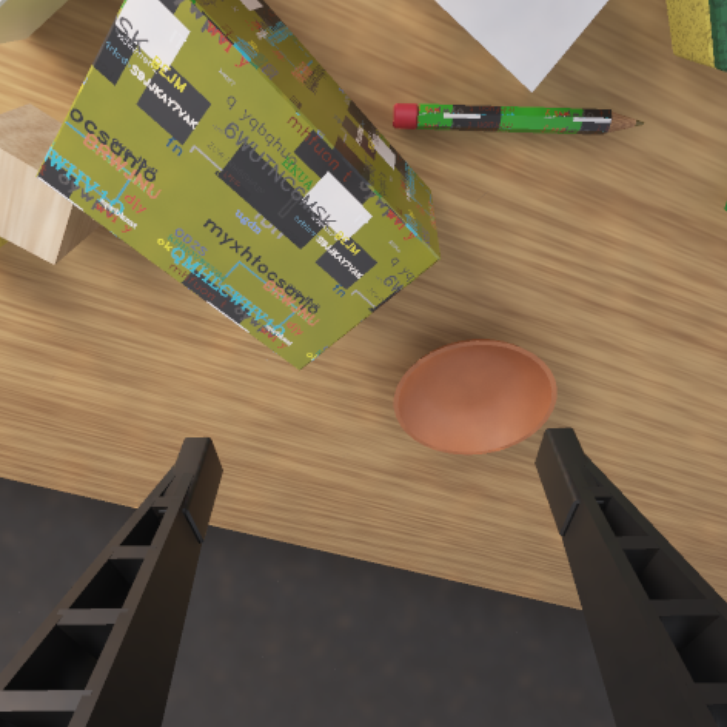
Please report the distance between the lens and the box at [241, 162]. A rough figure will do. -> 16 cm.
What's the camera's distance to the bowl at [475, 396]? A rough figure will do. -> 31 cm from the camera.
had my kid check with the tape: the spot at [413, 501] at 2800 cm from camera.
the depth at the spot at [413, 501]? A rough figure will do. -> About 40 cm, going by the photo. Is 2800 cm a typo?
